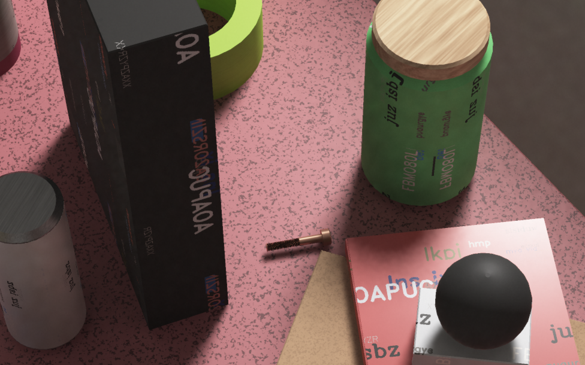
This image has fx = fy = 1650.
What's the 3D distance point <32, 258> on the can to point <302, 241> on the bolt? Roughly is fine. 21 cm
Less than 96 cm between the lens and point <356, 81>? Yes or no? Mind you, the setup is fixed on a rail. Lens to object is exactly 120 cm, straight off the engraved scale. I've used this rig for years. no
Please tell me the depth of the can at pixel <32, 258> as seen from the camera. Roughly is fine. 98 cm
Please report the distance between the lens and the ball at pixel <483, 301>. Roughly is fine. 92 cm
